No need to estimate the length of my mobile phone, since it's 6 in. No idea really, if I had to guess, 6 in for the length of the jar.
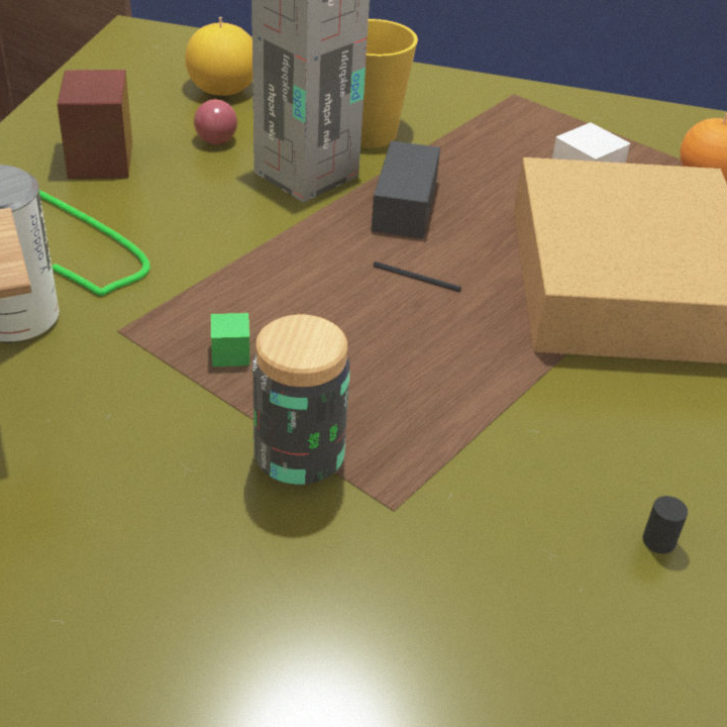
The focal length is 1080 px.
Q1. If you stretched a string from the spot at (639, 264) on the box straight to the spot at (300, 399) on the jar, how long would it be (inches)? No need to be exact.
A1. Approx. 13 in.

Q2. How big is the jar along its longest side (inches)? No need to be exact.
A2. Approx. 4 in.

